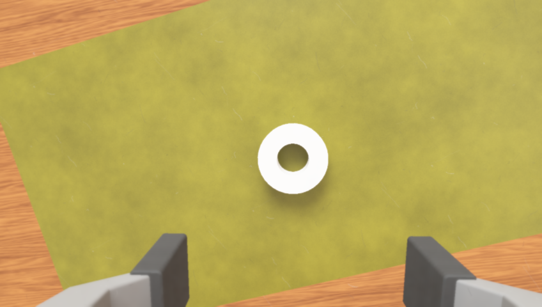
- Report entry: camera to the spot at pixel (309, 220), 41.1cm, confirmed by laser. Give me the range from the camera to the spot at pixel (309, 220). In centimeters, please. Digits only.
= 41.1
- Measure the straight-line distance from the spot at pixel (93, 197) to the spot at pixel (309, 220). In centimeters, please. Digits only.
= 27.4
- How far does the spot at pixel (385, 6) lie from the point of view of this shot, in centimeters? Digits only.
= 37.1
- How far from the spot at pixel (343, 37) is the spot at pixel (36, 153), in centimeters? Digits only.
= 40.3
